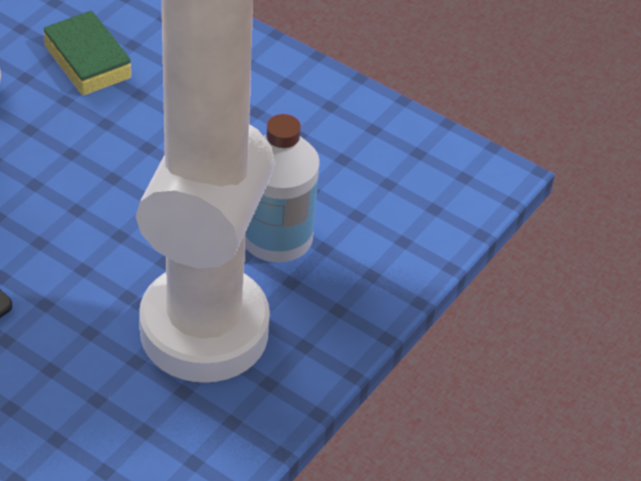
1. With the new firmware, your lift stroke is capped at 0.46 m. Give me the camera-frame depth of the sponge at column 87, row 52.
1.79 m.
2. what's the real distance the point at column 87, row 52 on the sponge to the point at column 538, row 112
1.27 m.
